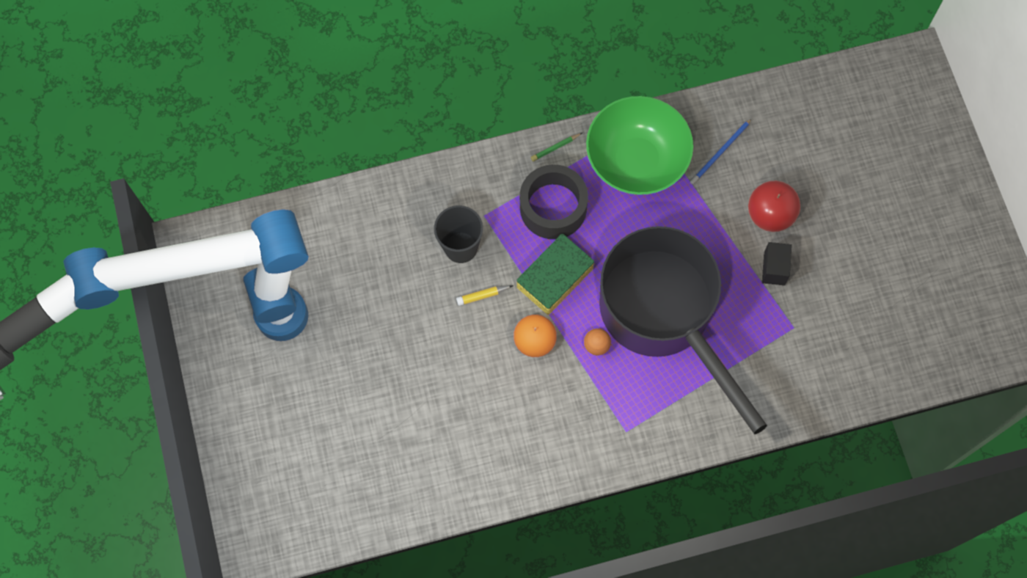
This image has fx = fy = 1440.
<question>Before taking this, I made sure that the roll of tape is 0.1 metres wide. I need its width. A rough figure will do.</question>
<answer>0.1 metres.</answer>
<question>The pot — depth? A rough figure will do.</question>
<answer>2.1 metres.</answer>
